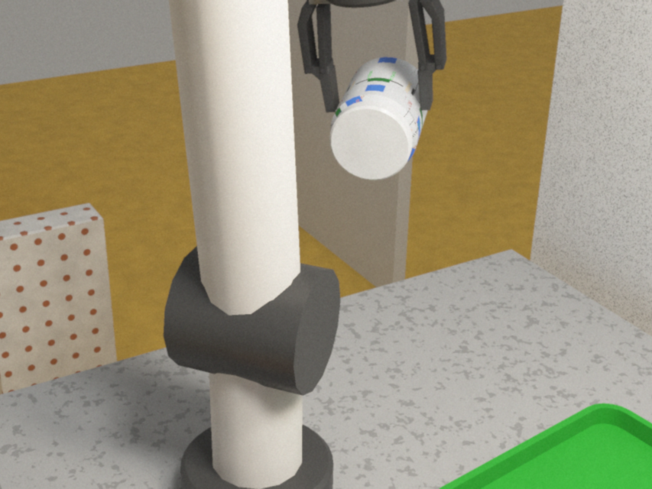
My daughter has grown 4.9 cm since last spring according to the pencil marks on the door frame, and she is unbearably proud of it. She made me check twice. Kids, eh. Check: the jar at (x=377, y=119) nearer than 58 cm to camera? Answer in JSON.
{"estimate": false}

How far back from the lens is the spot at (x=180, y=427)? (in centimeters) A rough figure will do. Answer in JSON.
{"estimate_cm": 89}

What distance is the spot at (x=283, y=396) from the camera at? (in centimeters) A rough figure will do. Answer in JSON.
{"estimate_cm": 74}

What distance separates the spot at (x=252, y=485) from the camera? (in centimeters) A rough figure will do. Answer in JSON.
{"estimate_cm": 77}

